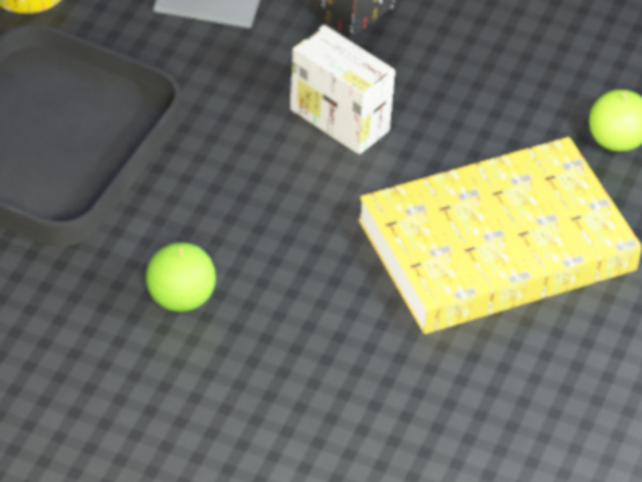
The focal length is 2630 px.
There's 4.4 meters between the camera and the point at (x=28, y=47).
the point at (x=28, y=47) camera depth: 4.4 meters
